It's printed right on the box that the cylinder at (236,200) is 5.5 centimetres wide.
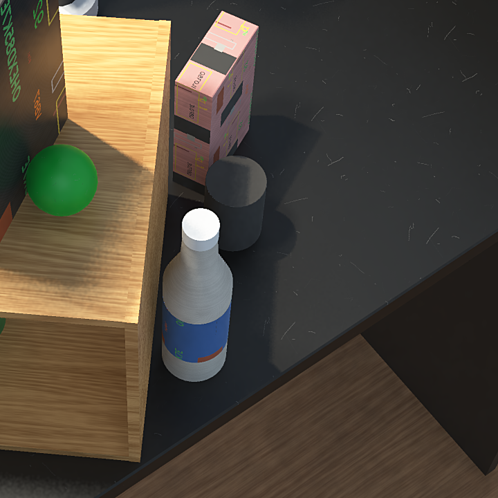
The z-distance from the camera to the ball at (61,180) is 112.3 centimetres.
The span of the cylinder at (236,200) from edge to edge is 5.5 centimetres.
